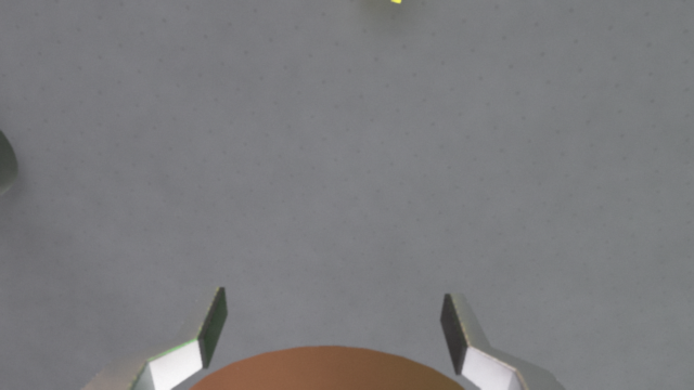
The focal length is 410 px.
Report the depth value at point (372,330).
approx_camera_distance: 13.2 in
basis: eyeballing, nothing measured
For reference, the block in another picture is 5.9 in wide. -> Around 14.5 in
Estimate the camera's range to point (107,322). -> Around 15.5 in
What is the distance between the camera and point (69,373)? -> Around 17.9 in
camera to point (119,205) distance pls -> Around 12.1 in
